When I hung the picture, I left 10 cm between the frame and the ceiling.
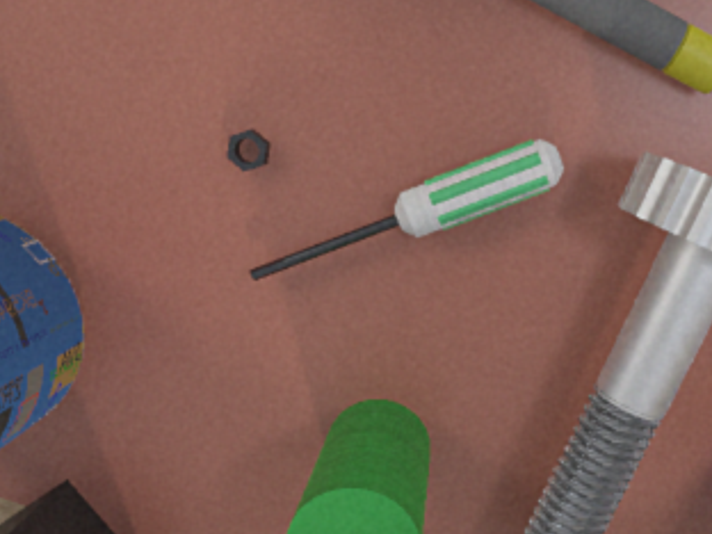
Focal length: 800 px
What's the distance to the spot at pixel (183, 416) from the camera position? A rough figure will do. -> Approx. 24 cm.
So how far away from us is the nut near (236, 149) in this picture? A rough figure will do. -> Approx. 22 cm.
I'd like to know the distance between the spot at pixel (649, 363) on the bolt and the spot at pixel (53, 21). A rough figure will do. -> Approx. 17 cm.
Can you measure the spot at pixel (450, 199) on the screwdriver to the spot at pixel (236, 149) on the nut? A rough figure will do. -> Approx. 6 cm.
